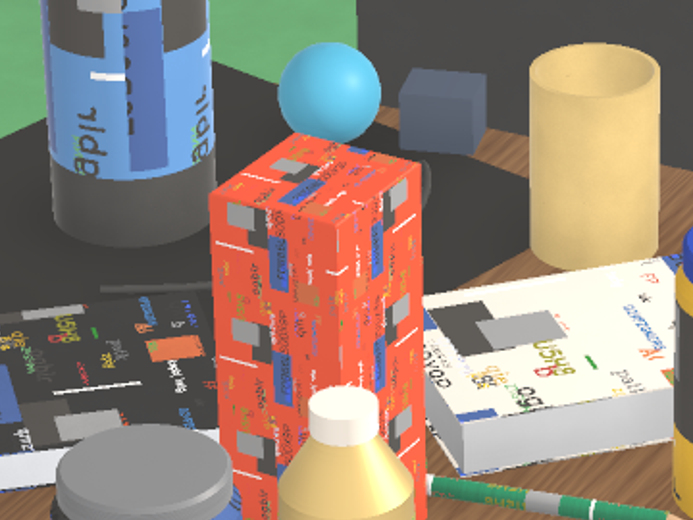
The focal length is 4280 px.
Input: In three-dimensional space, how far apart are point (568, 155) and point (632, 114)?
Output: about 4 centimetres
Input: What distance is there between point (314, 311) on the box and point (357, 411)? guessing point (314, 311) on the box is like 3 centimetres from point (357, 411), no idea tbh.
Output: about 8 centimetres
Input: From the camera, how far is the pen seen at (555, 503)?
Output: about 201 centimetres
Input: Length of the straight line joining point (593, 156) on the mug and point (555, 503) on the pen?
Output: about 25 centimetres
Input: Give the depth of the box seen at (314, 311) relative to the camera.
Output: about 190 centimetres
